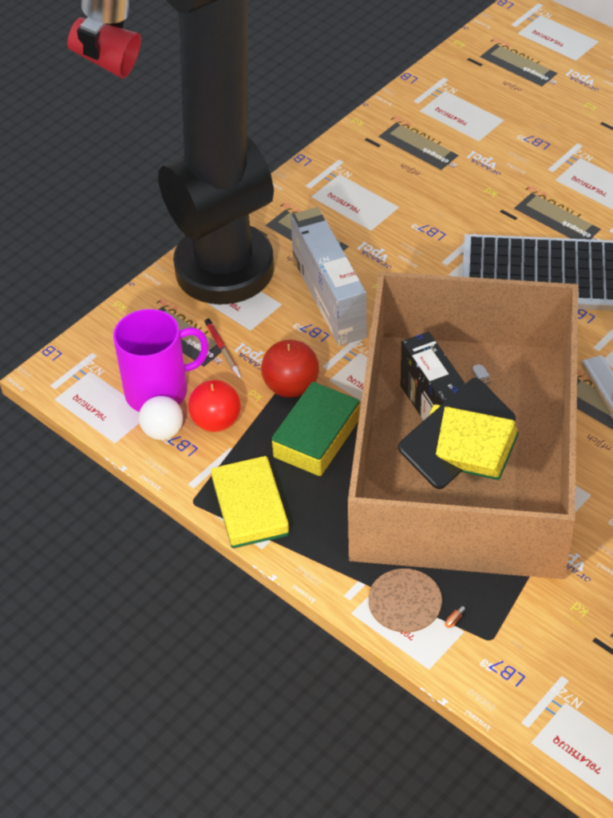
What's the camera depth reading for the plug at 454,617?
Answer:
176cm
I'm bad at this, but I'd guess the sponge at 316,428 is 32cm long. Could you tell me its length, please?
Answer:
12cm
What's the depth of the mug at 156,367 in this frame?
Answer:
192cm
